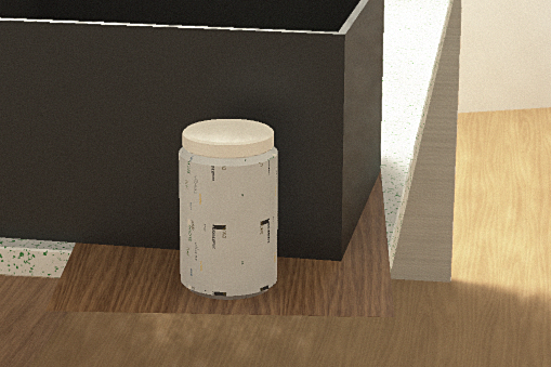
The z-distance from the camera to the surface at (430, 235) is 3.21 metres.
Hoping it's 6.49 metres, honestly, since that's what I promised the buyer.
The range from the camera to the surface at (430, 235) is 3.21 metres.
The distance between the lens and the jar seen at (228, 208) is 1.43 metres.
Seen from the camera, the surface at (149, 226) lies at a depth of 1.58 metres.
